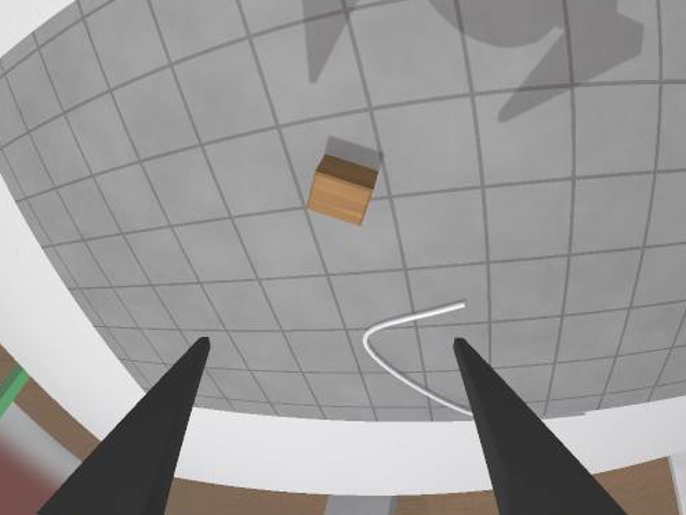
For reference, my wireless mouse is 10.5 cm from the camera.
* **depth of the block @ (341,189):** 22.3 cm.
